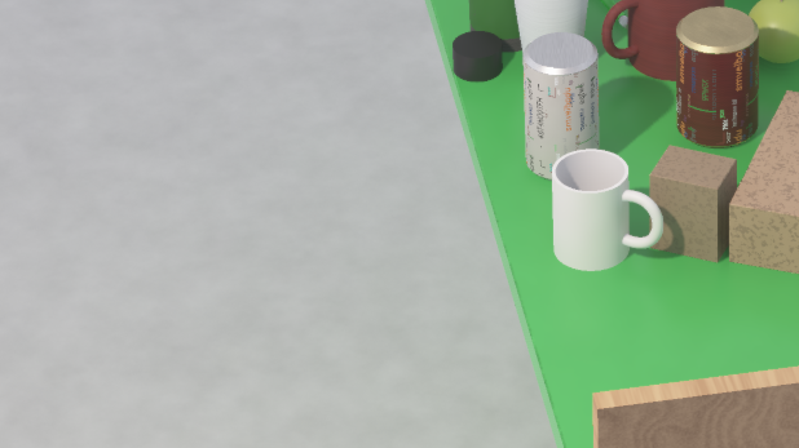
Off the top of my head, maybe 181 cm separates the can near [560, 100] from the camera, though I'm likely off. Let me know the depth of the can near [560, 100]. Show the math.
Real size: about 6.4 cm
Edges: (525, 106), (598, 105)
Size in the image = sqrt((598 - 525)^2 + (106 - 105)^2) = 73 px
Focal length: about 4420 px
Depth = focal length * real size / size in the image = 4420 * 6.4 / 73 = 387.5 cm
